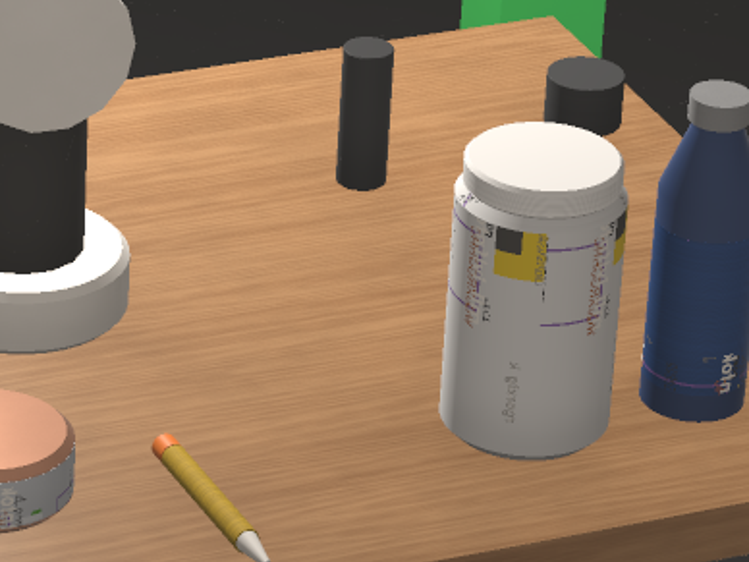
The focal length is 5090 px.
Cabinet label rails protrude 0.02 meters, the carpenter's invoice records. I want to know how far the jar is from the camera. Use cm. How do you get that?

Actual size ≈ 8.1 cm
Endpoints: (448, 284), (618, 298)
Size in pixels = sqrt((618 - 448)^2 + (298 - 284)^2) = 171 px
Distance from the camera = focal length * actual size / size in pixels = 5090 * 8.1 / 171 = 241.1 cm
